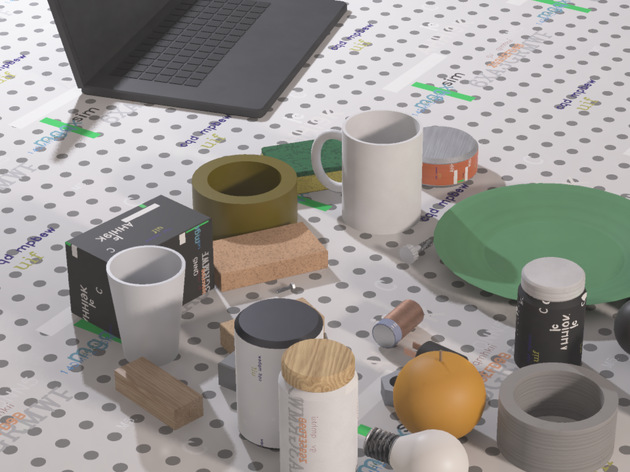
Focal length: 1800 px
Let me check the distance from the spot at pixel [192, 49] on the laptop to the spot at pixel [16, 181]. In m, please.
0.36

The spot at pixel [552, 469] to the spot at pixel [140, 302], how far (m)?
0.39

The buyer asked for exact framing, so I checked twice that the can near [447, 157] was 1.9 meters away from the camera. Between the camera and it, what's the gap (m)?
1.9

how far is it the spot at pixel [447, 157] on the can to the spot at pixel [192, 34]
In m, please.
0.48

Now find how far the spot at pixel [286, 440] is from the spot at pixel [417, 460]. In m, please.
0.11

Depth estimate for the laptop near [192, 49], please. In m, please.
2.2

